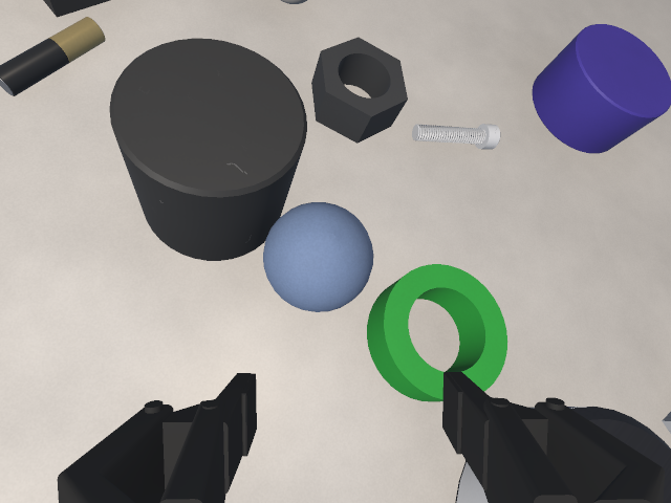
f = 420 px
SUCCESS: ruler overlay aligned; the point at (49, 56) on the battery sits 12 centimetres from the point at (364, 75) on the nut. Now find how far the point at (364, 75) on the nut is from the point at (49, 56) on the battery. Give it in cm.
Straight line: 12 centimetres.
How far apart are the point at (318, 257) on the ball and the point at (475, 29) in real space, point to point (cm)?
Straight line: 18.1 centimetres.
